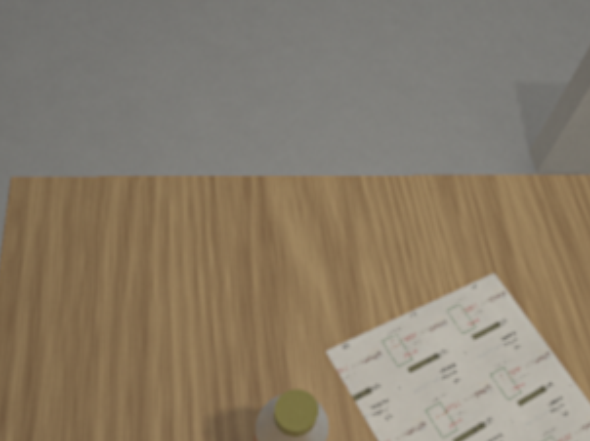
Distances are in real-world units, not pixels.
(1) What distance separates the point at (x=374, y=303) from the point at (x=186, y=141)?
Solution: 48.9 inches
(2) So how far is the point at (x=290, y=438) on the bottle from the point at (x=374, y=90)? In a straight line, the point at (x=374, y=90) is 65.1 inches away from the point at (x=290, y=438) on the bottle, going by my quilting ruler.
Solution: 65.1 inches
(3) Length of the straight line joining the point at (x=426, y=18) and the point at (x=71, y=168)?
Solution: 50.8 inches
